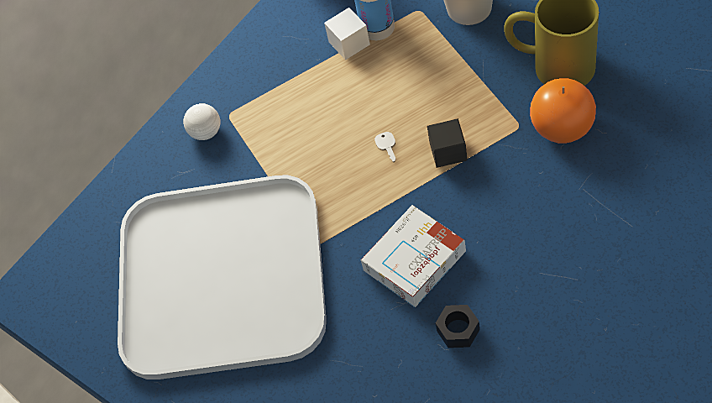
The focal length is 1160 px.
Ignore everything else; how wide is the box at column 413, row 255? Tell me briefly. Somewhere near 0.089 m.
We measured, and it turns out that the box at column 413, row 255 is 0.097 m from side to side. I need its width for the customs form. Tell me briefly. 0.097 m wide.
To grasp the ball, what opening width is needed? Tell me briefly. 0.044 m
